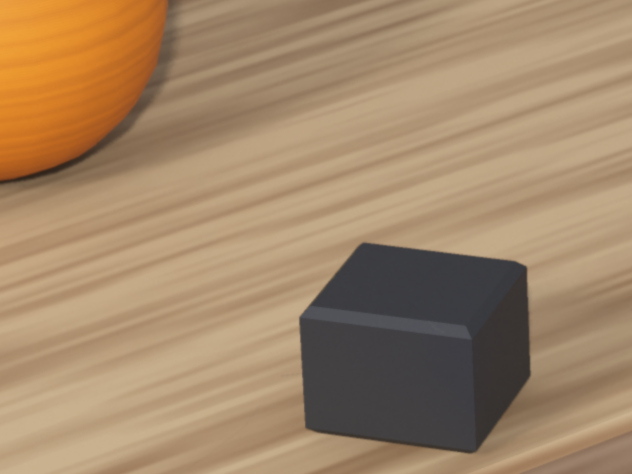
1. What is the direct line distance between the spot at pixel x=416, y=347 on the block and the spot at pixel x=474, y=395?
I get 12 mm.
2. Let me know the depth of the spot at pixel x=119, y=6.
The spot at pixel x=119, y=6 sits about 827 mm away.
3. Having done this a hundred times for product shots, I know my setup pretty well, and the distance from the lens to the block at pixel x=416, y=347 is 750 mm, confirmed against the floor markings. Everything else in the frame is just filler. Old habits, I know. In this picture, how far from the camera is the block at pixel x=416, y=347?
The camera is 750 mm from the block at pixel x=416, y=347.
